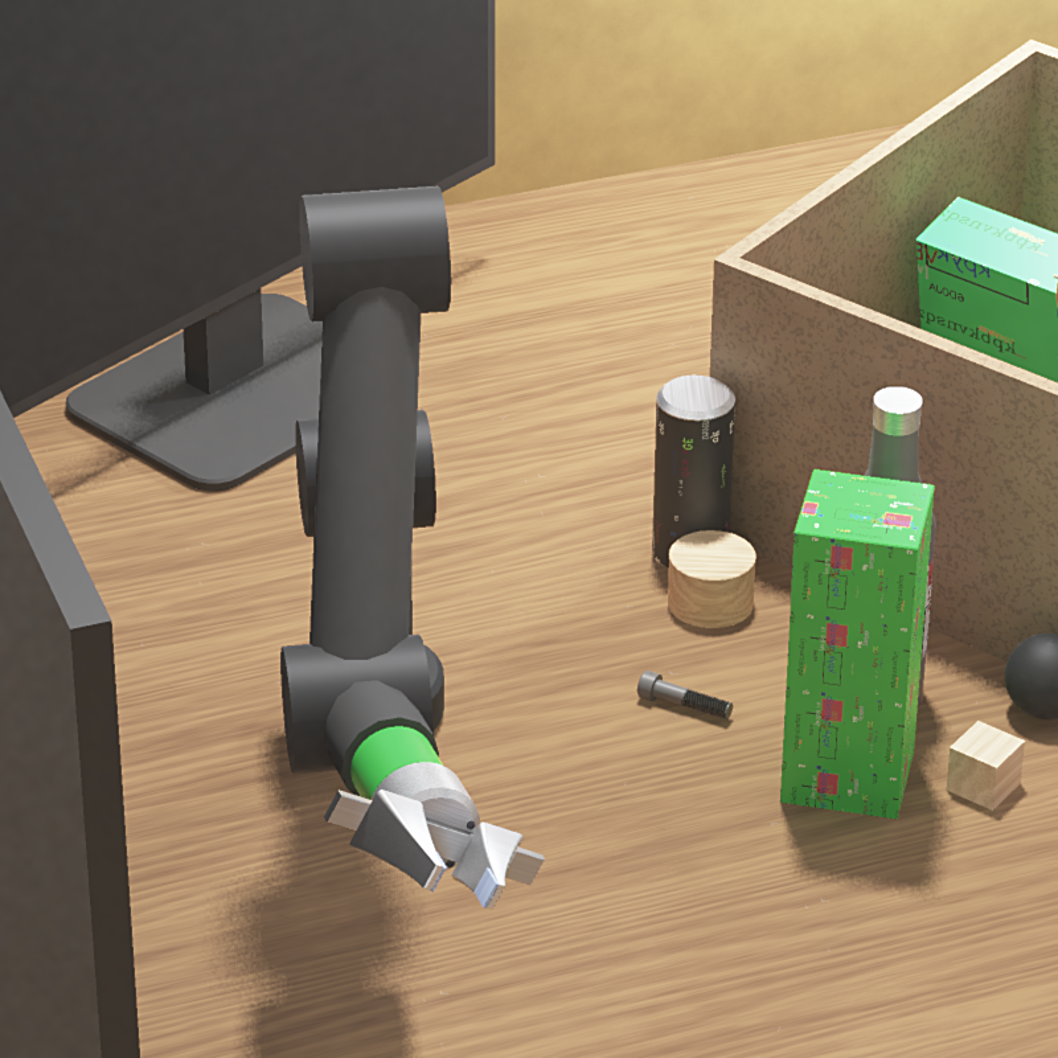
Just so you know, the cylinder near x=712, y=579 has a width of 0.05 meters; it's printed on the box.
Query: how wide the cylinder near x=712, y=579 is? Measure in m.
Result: According to the information above, 0.05 meters.
